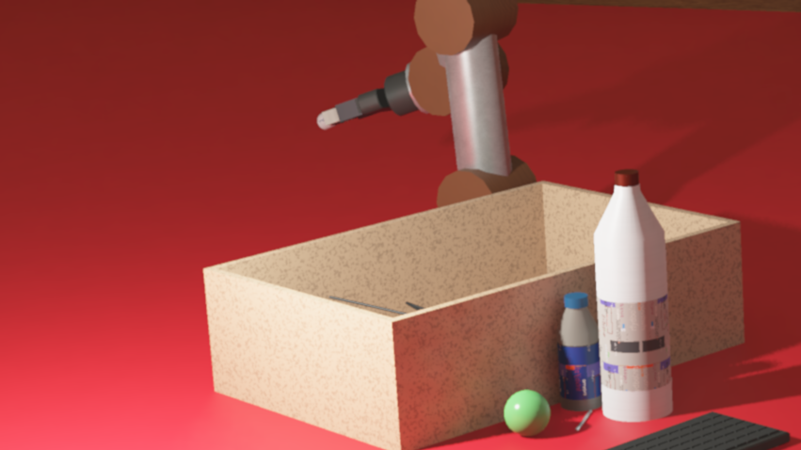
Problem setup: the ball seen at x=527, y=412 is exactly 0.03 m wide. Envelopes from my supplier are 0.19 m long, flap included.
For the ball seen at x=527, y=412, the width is 0.03 m.
